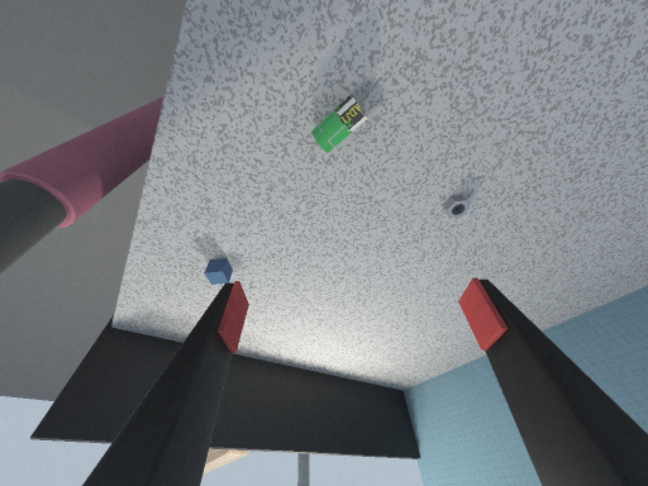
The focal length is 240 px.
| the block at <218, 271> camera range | 43 centimeters |
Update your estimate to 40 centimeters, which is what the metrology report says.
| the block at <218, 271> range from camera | 40 centimeters |
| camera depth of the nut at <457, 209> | 37 centimeters |
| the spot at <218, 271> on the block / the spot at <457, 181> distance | 39 centimeters |
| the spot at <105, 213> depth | 115 centimeters |
